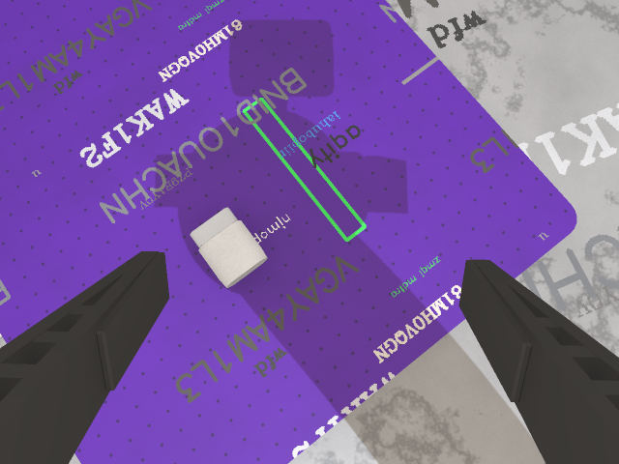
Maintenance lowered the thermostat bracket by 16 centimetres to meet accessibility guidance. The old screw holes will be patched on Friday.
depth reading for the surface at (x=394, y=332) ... 23 centimetres
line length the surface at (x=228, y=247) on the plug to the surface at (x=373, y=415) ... 11 centimetres
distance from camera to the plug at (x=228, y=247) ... 23 centimetres
